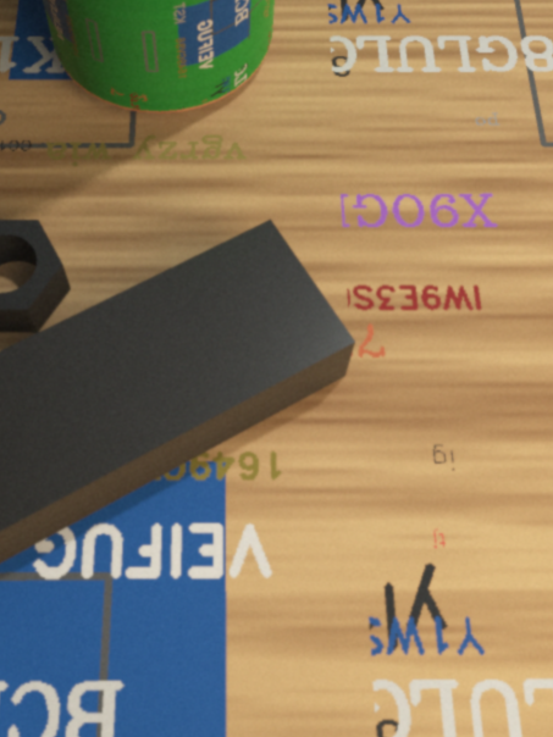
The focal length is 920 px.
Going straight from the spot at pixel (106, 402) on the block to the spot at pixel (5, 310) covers 4 centimetres.
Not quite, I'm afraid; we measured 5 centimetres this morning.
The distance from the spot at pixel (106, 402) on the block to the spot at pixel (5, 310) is 5 centimetres.
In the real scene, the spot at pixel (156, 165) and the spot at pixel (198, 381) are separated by 10 centimetres, point to point.
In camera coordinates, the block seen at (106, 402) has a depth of 26 centimetres.
